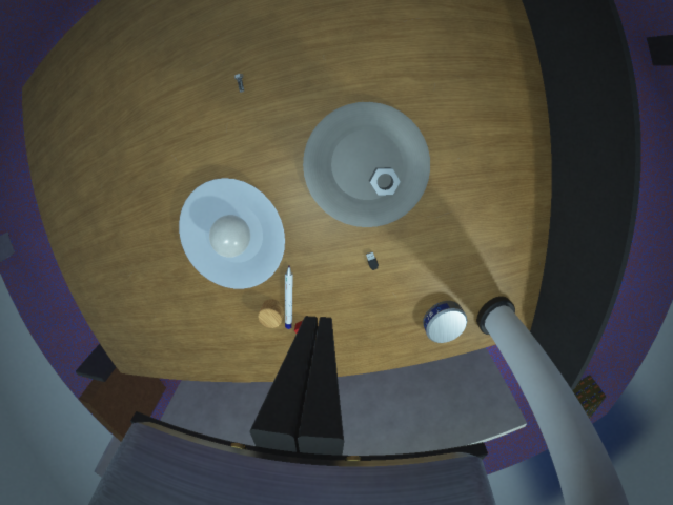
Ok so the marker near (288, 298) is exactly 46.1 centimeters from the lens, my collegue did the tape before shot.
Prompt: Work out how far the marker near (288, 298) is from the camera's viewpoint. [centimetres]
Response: 46.1 centimeters

